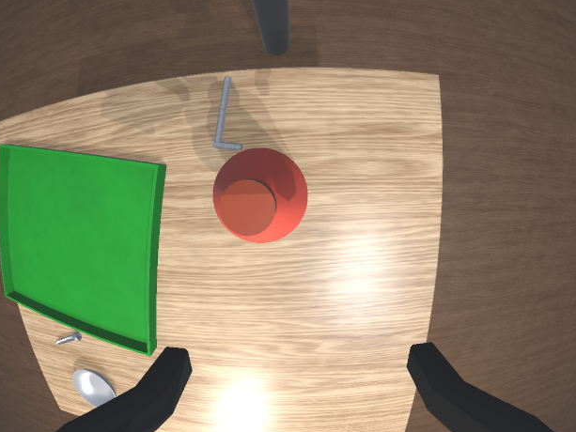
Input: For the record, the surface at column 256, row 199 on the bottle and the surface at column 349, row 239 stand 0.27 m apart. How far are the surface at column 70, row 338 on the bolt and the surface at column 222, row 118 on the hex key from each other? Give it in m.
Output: Approx. 0.51 m
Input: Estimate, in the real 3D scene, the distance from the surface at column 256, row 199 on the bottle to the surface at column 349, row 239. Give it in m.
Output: 0.27 m
